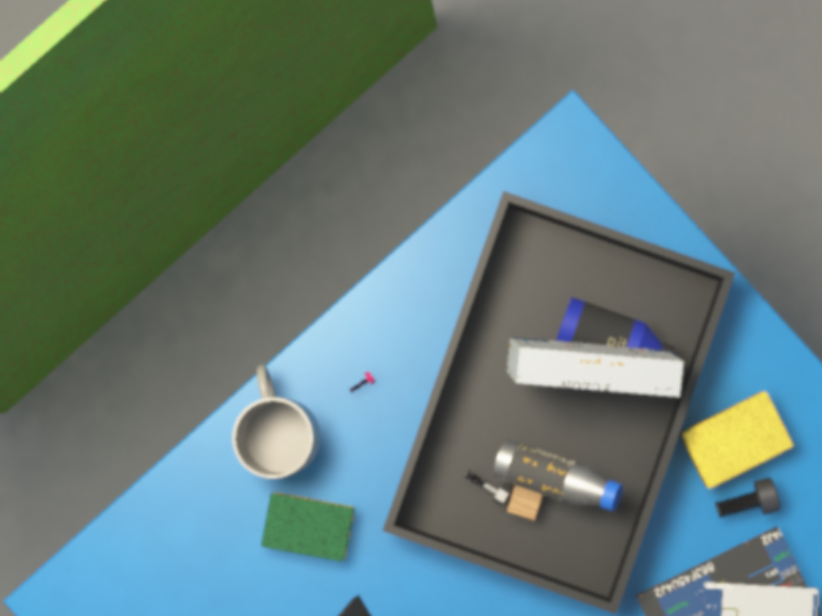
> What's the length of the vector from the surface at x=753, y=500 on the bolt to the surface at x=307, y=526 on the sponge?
Straight line: 0.48 metres.
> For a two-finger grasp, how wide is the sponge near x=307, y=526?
Something like 0.06 metres.
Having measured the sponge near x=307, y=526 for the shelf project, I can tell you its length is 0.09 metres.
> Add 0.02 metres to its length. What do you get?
Going by the figure you gave, it's 0.11 metres.
